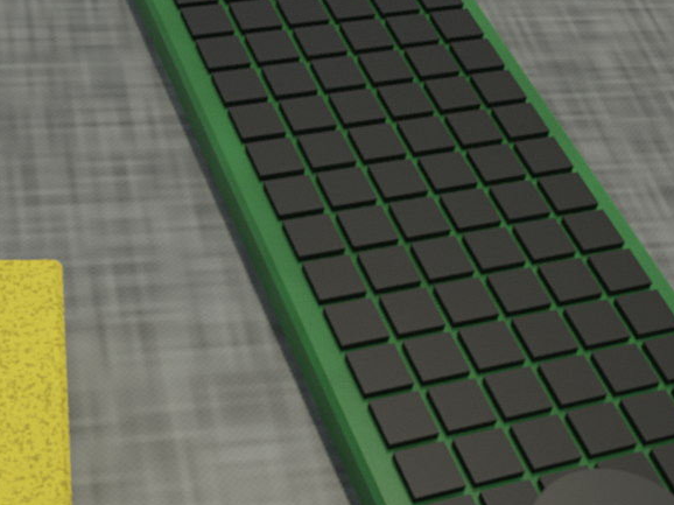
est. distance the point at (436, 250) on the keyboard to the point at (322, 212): 4 centimetres
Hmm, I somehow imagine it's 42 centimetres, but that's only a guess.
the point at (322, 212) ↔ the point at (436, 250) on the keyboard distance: 4 centimetres
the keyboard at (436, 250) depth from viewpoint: 47.4 centimetres
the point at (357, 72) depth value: 53.1 centimetres
